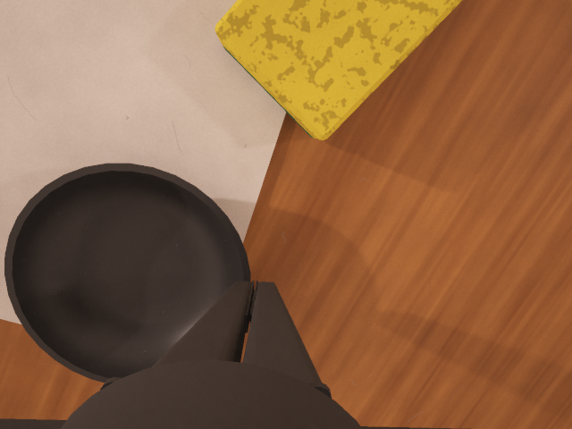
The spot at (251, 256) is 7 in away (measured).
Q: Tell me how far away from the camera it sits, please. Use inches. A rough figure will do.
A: 7 in
